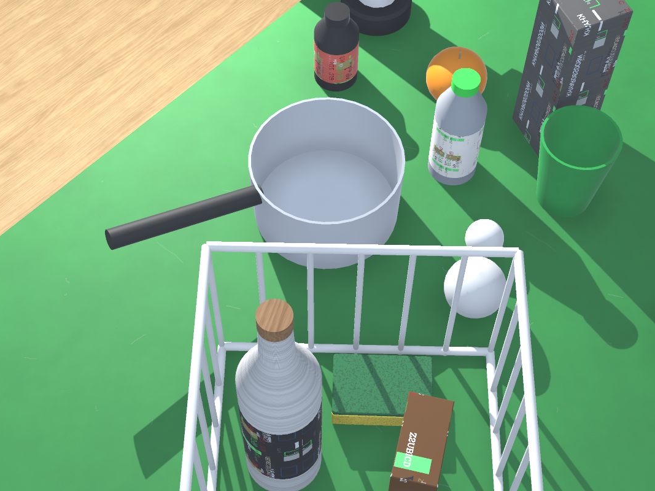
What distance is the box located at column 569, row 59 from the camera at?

120.3 cm

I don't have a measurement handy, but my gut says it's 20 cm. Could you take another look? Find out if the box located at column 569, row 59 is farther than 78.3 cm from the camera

yes

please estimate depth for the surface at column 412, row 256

104.9 cm

